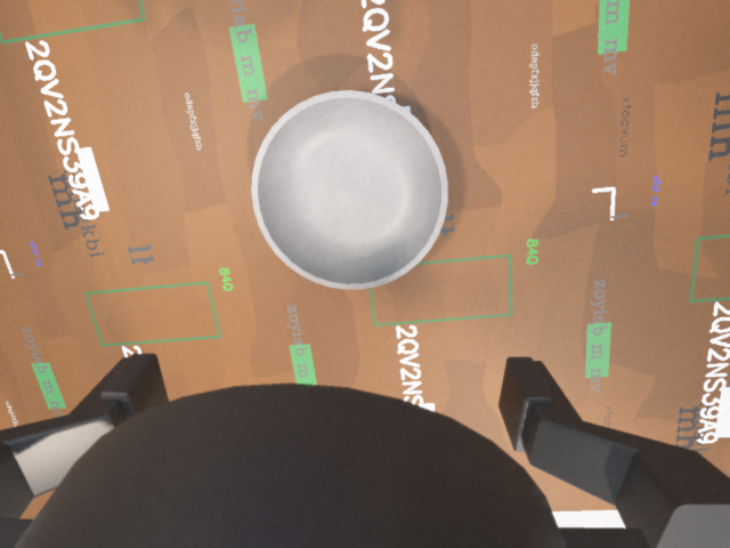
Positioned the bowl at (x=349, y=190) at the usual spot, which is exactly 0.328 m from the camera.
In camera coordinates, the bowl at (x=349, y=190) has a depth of 0.328 m.
